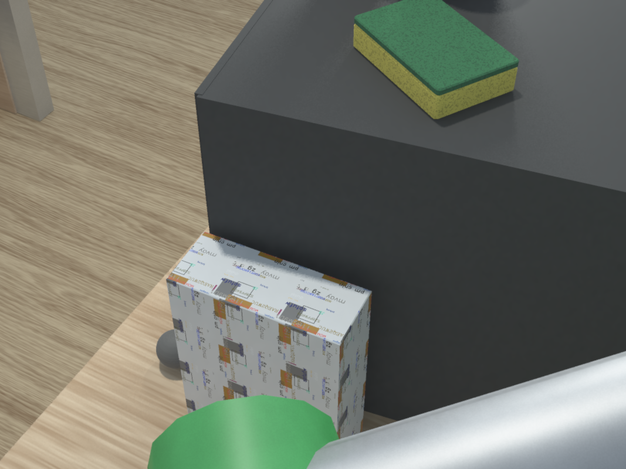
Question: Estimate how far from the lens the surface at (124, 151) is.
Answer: Maybe 249 cm.

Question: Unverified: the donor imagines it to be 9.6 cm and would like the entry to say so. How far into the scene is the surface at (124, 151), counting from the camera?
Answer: I'd say 249 cm.

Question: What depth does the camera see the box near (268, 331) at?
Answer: Somewhere near 74.1 cm.

